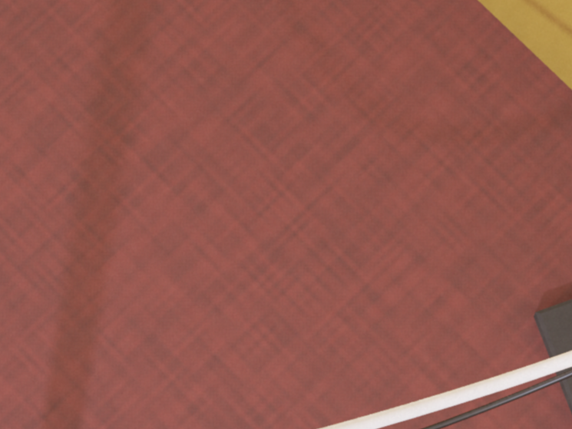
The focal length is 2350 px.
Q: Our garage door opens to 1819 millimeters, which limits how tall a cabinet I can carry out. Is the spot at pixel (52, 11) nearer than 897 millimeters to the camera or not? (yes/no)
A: No
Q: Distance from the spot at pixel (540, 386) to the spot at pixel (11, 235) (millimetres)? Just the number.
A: 333
